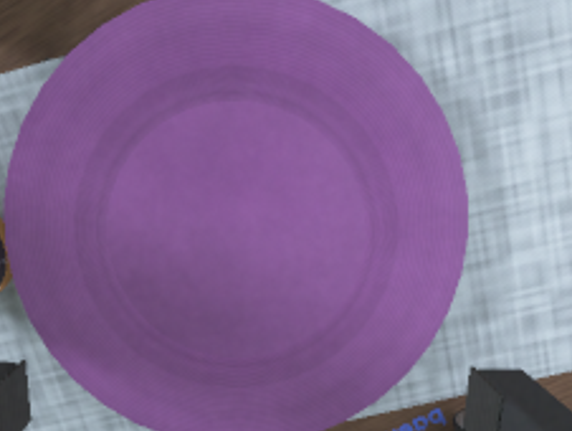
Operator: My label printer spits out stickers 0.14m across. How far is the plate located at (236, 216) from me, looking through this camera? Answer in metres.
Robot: 0.318m
